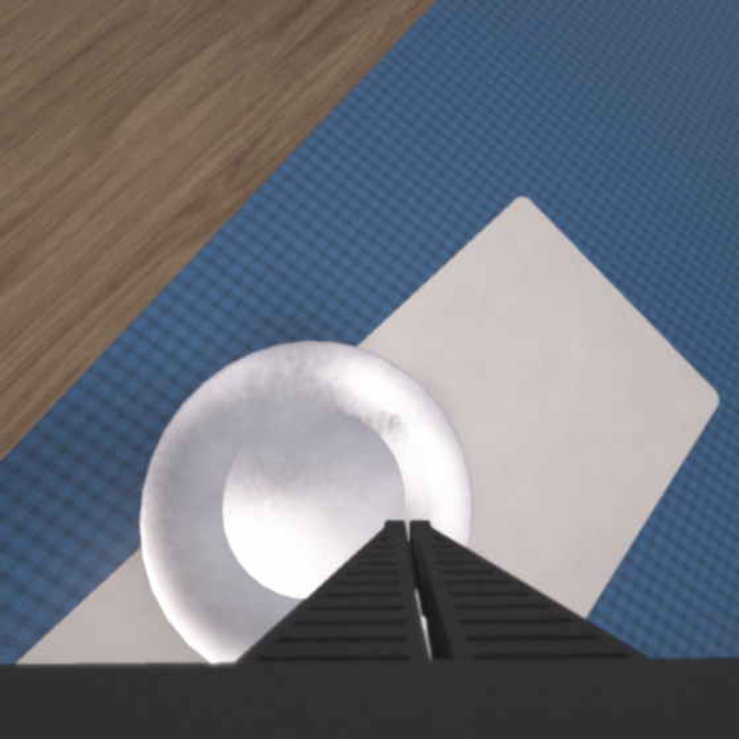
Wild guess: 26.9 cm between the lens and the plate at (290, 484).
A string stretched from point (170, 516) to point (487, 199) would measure 40.2 cm.
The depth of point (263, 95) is 141.4 cm.
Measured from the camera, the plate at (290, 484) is 34.2 cm away.
